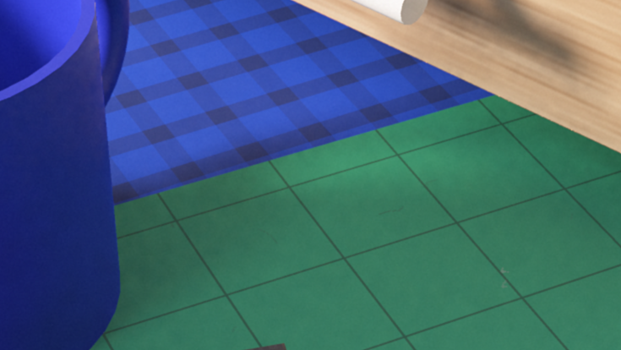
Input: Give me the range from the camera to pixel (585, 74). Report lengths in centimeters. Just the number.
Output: 44.8
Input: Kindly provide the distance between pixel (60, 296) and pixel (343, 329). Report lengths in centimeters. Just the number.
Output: 7
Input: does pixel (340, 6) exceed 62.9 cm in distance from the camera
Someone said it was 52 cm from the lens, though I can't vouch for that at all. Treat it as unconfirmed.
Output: no
